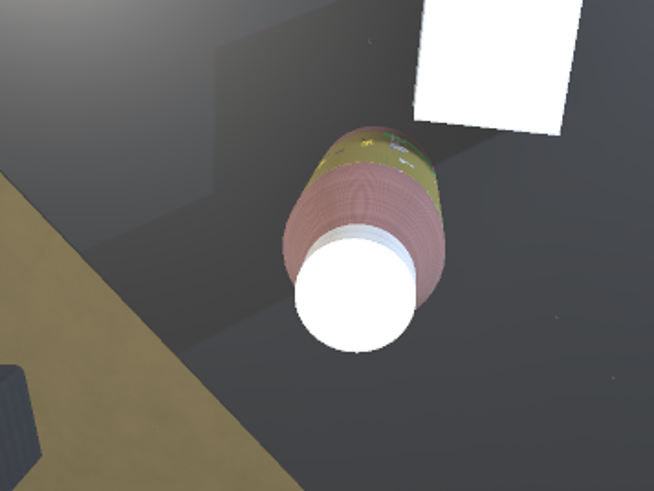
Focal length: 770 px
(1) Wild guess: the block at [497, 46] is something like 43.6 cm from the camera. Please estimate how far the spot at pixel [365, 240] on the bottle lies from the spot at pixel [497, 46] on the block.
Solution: Approximately 9.5 cm
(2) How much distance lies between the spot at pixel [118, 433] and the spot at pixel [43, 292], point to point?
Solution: Approximately 26.2 cm
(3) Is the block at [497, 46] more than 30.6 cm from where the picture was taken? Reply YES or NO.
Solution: NO
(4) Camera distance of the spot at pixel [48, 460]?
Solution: Approximately 133.5 cm
